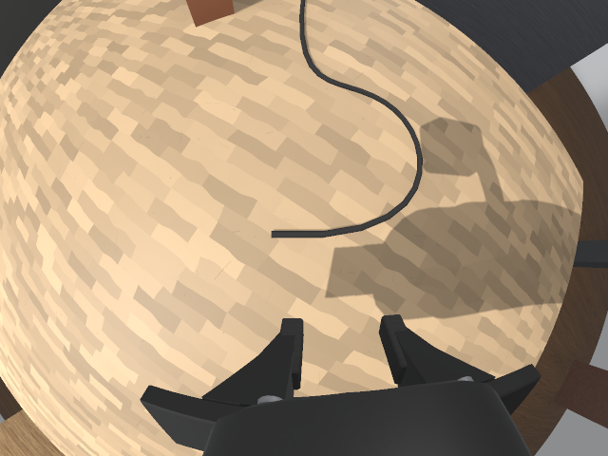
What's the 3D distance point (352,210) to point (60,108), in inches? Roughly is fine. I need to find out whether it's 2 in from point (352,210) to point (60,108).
Roughly 10 in.
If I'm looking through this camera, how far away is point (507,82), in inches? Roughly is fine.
Roughly 6 in.
